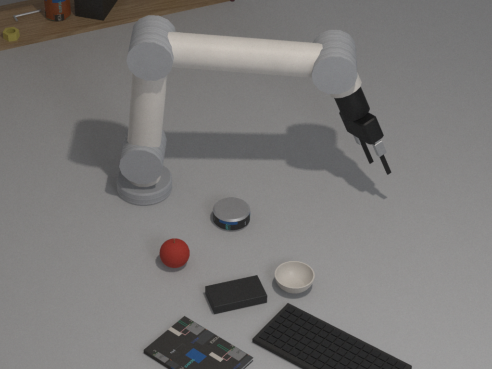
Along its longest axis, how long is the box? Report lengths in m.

That's around 0.12 metres.

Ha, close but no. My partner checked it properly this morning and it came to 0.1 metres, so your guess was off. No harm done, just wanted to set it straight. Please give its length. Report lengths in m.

0.1 metres end to end.

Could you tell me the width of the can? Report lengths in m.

0.07 metres wide.

